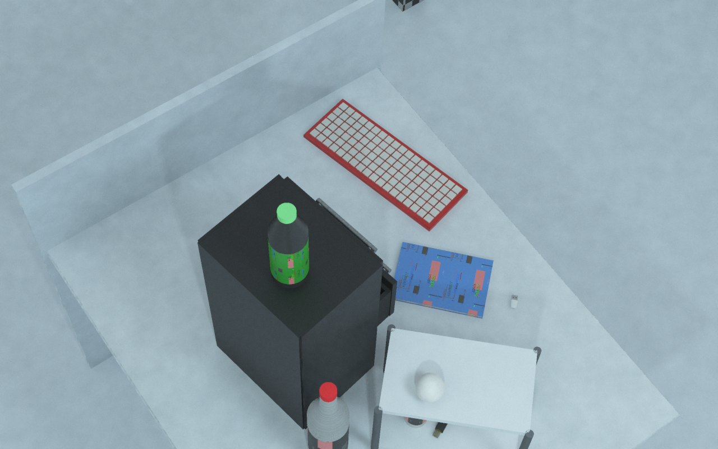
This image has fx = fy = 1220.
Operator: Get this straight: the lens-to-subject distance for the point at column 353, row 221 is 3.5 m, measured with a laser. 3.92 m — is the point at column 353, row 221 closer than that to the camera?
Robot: yes
